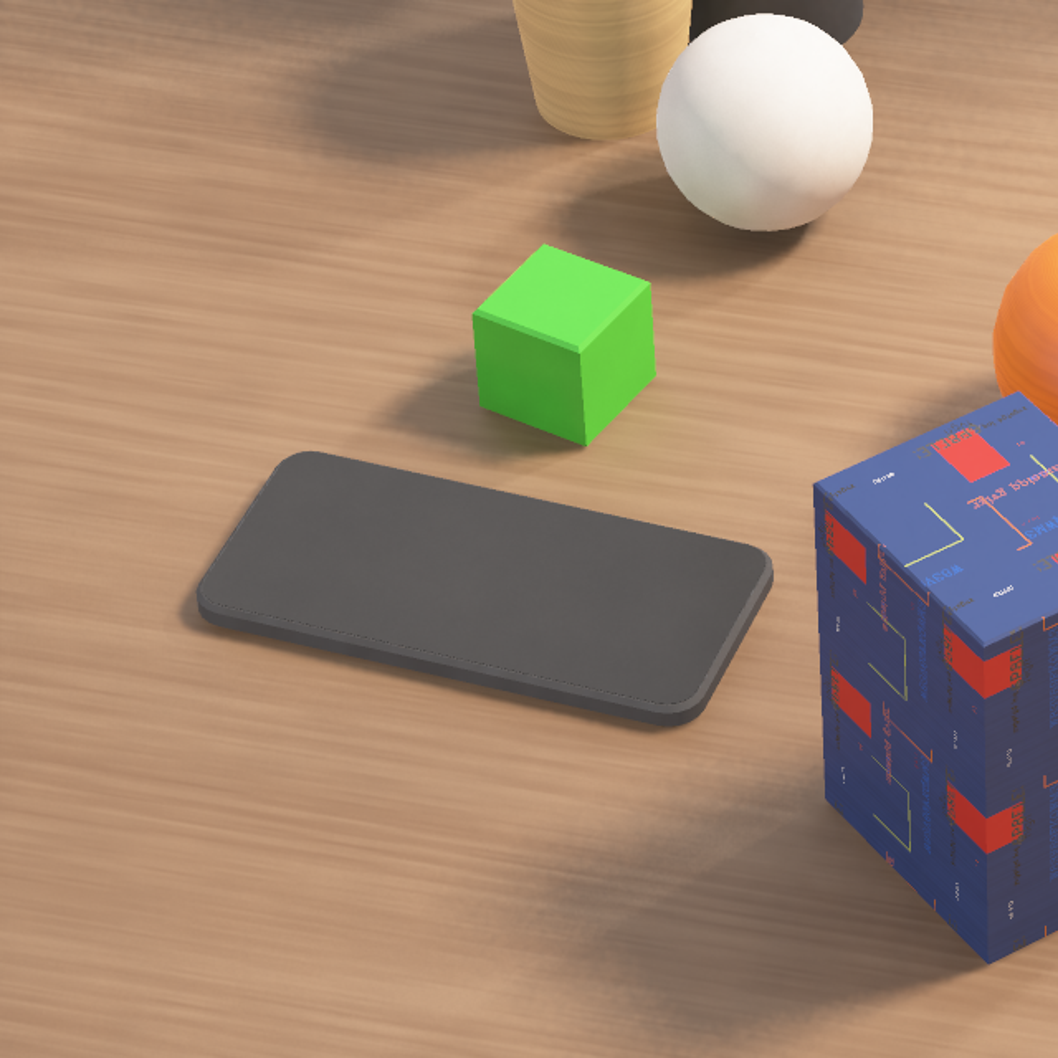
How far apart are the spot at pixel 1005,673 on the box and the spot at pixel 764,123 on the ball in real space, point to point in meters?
Around 0.31 m

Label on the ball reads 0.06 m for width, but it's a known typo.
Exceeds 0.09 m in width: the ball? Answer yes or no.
No

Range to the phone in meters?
Around 1.67 m

